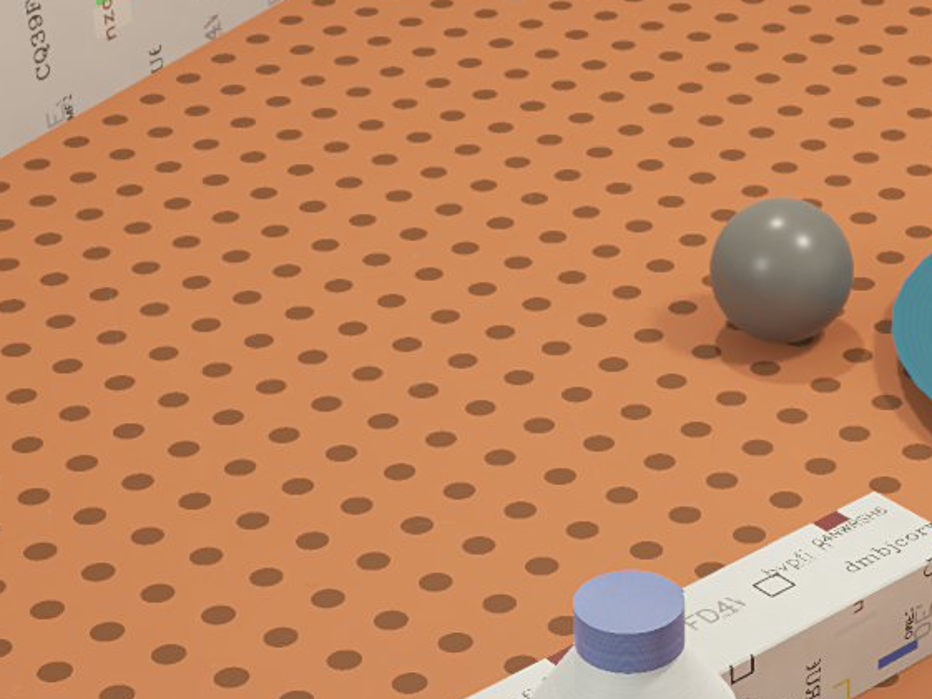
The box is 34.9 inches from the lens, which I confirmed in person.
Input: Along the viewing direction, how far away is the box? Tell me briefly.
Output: The depth is 34.9 inches.
